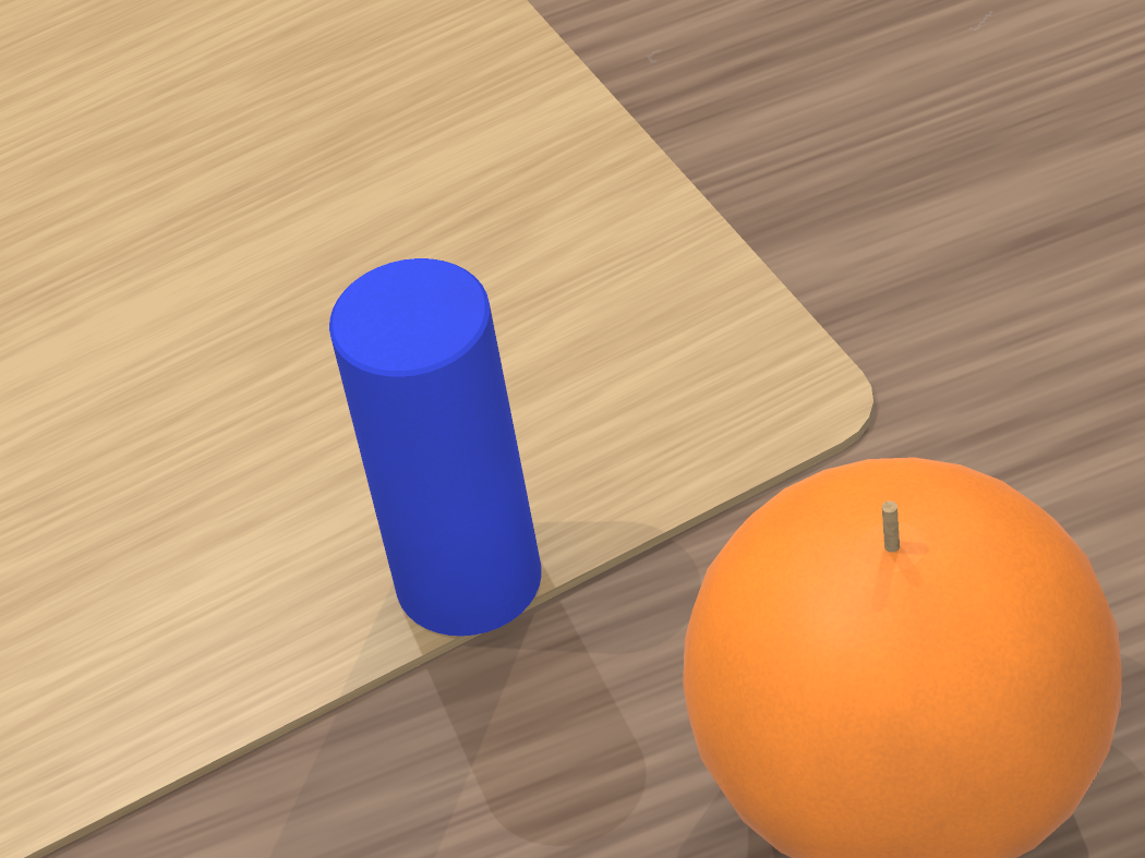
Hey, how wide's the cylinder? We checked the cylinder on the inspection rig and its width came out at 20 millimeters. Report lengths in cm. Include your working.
Physical size: about 2.0 cm, as given
No estimate is needed, so the answer is 2.0 cm.
